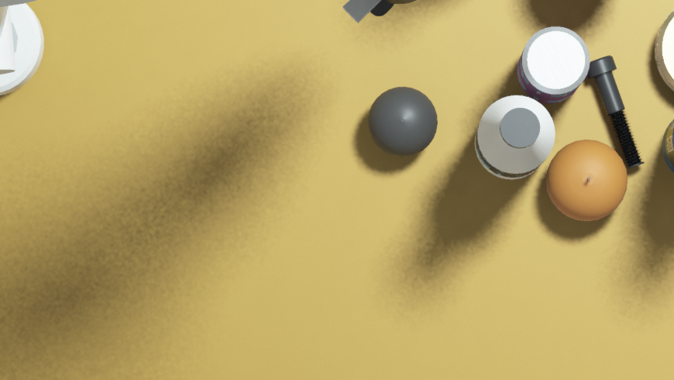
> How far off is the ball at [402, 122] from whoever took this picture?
About 2.88 m.
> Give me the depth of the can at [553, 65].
About 2.8 m.
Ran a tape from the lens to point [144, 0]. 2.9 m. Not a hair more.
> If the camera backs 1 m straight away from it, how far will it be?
3.9 m.
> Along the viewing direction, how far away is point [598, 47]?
About 2.89 m.
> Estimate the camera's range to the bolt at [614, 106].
About 2.87 m.
